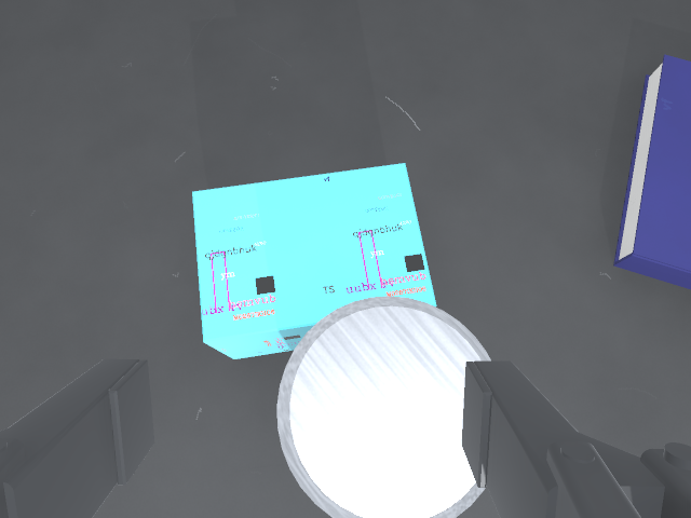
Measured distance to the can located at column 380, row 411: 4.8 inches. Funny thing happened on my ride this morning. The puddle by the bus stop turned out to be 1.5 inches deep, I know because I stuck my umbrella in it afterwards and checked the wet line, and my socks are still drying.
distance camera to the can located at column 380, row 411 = 4.8 inches
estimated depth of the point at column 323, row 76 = 11 inches
